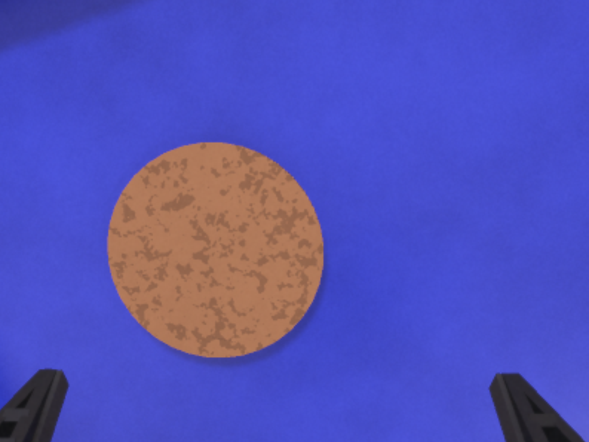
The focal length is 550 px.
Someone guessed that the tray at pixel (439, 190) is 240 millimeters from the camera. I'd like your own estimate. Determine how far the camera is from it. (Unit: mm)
220 millimeters

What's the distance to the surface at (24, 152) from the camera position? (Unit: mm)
225 millimeters

